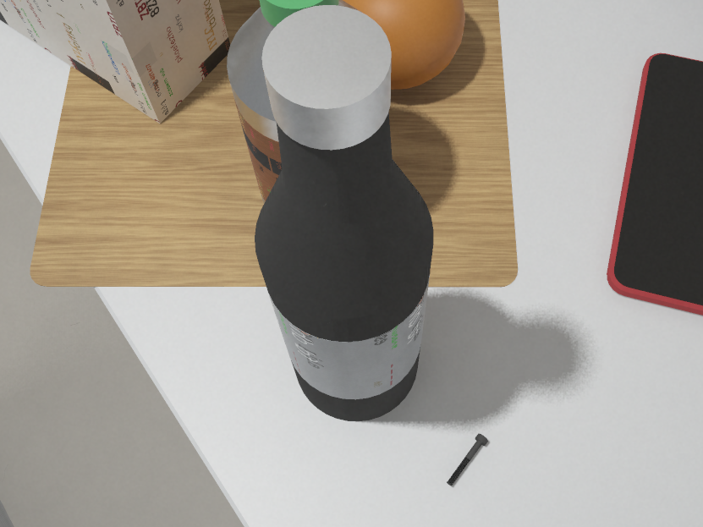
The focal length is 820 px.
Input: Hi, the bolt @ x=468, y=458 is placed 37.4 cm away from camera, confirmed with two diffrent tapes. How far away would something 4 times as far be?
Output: 149.6 cm.
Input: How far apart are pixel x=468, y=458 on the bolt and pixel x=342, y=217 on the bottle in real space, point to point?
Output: 18.6 cm.
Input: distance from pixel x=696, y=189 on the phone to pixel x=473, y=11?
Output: 16.8 cm.
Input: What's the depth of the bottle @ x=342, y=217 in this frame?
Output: 22.9 cm.
